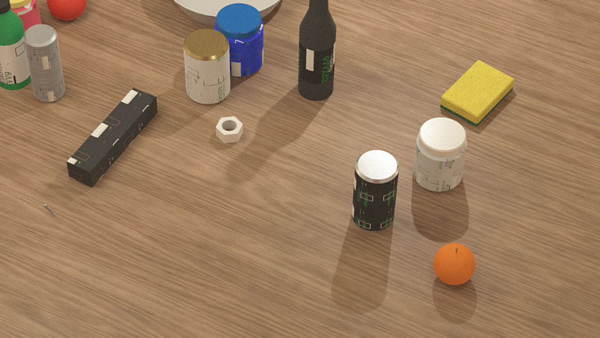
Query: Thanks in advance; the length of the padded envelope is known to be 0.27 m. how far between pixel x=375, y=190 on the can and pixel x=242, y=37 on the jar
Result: About 0.39 m.
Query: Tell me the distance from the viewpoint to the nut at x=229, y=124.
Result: About 2.3 m.
